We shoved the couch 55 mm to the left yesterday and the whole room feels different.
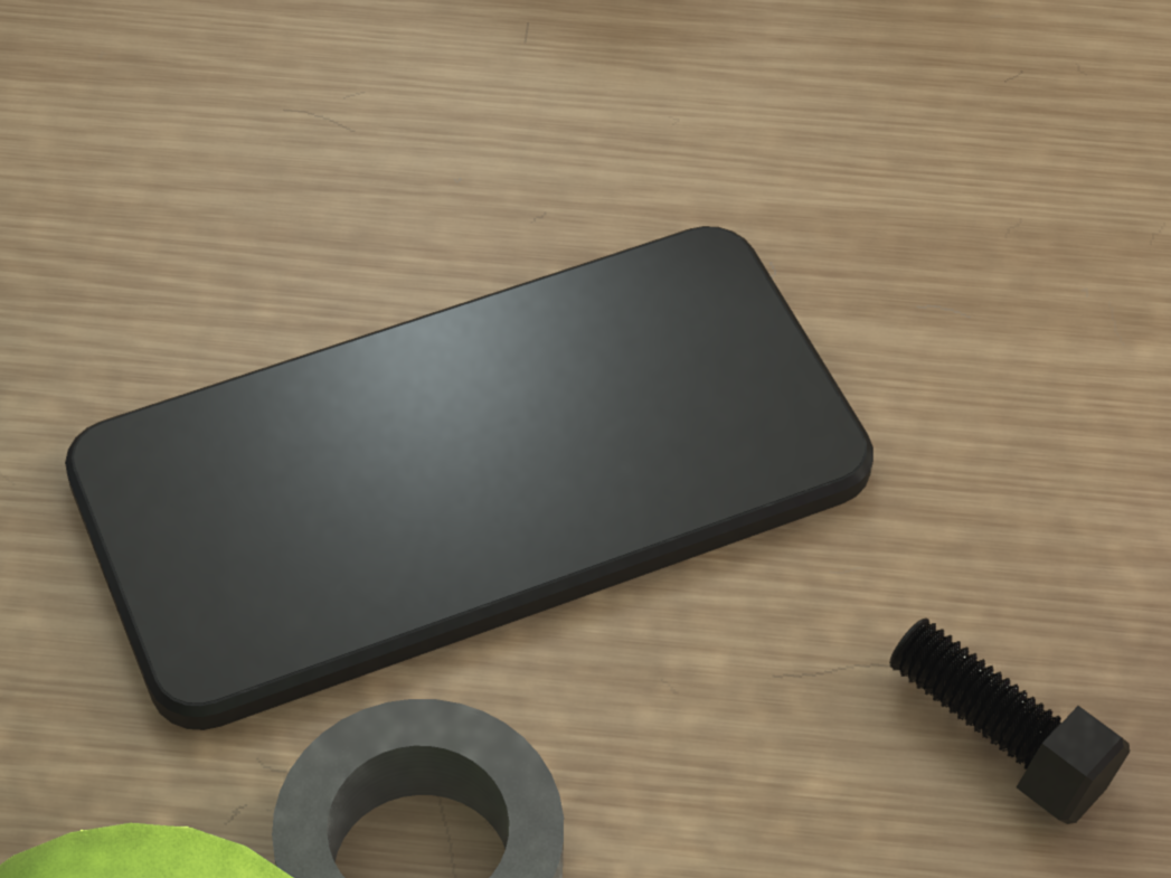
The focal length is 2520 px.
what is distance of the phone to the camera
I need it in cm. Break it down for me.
Physical size ≈ 15.1 cm
Edges: (110, 592), (810, 341)
Apparent size = √((810 - 110)² + (592 - 341)²) = 744 px
Depth = focal length · physical size / apparent size = 2520 · 15.1 / 744 = 51.1 cm
